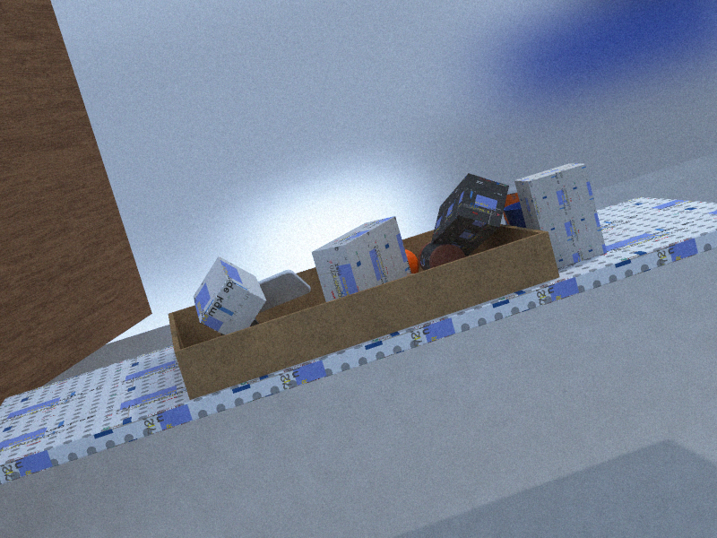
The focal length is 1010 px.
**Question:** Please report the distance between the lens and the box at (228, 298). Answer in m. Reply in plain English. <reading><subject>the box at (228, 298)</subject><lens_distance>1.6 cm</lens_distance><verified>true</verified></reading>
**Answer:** About 1.55 meters, going by the photo. Is 1.6 cm a typo?

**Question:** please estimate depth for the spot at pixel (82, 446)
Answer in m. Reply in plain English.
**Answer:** 1.45 meters, roughly.

